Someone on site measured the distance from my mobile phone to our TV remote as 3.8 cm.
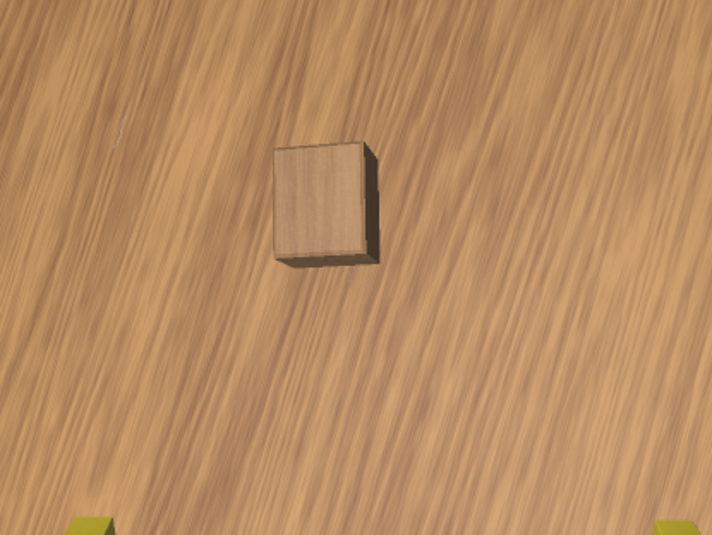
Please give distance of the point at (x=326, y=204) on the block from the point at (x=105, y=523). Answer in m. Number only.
0.149
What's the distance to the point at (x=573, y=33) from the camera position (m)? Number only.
0.268
